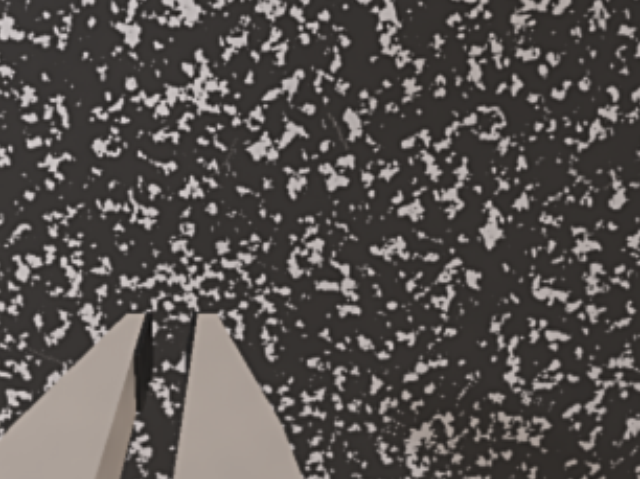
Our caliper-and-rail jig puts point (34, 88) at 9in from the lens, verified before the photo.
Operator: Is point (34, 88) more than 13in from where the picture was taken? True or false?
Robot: false
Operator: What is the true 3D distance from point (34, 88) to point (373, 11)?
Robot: 4in
